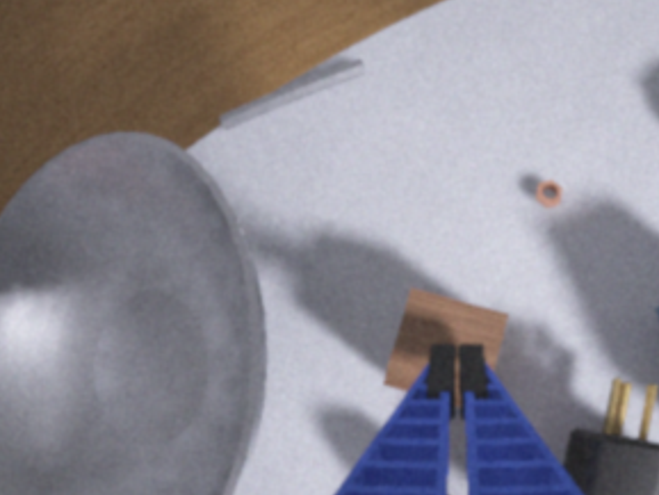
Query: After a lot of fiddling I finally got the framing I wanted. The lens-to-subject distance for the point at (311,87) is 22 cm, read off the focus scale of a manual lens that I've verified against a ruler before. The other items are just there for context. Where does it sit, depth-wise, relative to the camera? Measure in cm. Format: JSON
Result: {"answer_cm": 22}
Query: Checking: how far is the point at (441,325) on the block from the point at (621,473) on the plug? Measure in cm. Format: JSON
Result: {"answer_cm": 7.1}
